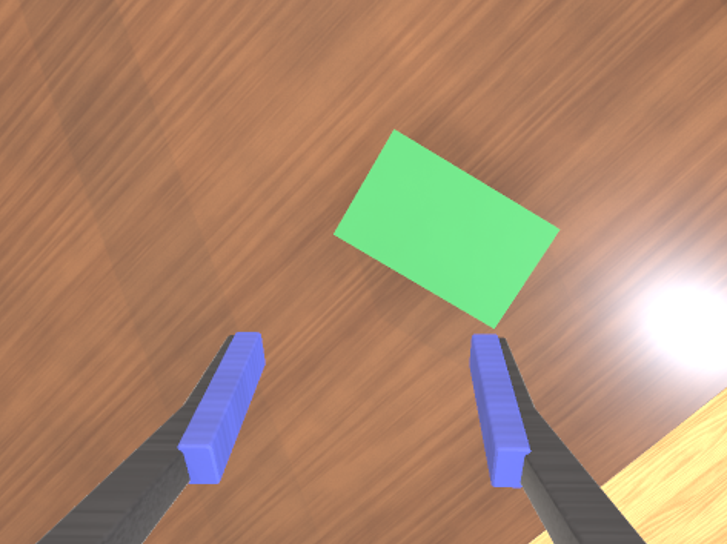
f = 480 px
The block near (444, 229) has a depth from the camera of 222 mm.
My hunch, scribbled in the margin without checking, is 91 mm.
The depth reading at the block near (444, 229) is 222 mm.
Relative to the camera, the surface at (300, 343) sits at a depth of 285 mm.
